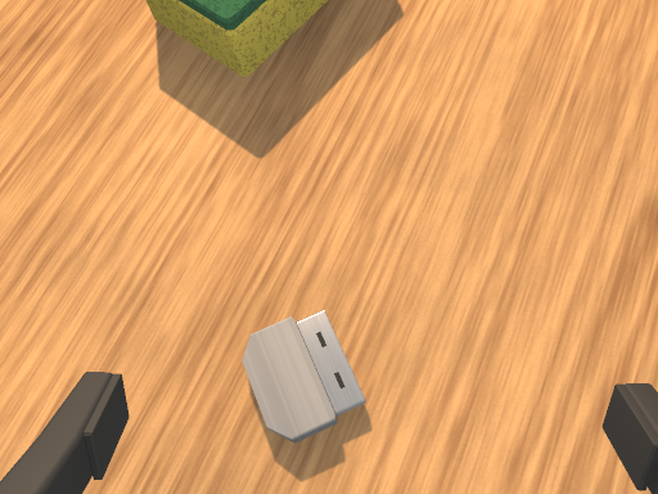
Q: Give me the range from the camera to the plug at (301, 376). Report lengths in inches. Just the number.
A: 7.6
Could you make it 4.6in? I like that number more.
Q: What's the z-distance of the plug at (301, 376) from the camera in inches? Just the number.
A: 7.6
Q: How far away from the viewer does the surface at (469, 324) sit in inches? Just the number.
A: 8.1
